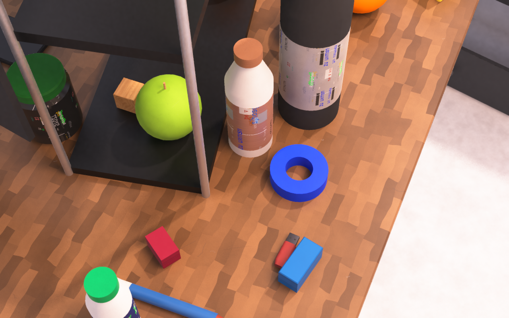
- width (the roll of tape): 66 millimeters
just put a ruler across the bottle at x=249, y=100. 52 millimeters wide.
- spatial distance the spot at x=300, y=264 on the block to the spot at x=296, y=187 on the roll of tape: 99 millimeters
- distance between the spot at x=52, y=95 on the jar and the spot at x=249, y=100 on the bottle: 225 millimeters
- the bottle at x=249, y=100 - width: 52 millimeters
